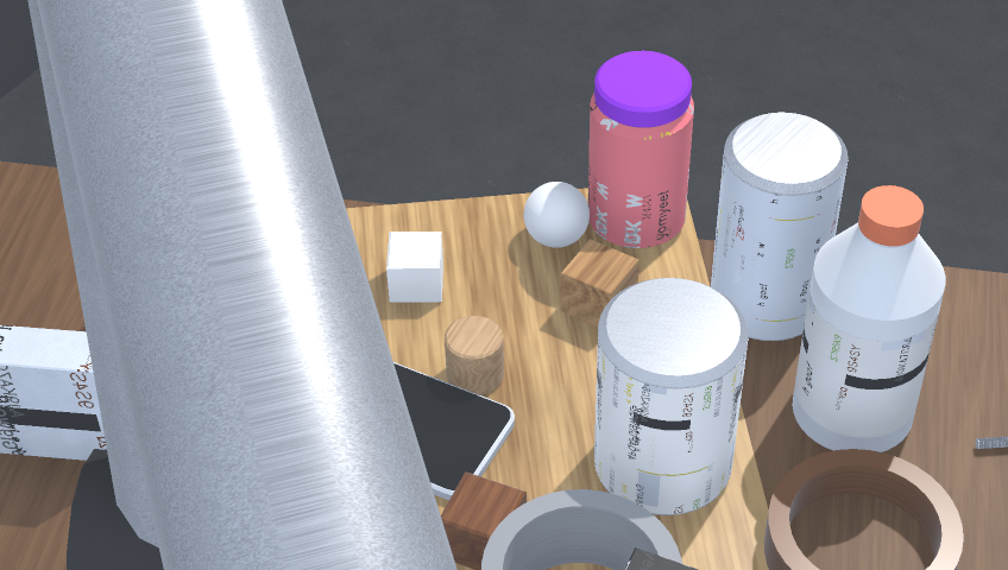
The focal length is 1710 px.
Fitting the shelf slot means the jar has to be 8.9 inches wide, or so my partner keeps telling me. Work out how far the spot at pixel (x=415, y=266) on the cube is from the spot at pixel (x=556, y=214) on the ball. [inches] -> About 3.6 inches.
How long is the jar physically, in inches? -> About 4.7 inches.
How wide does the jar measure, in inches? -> About 2.3 inches.
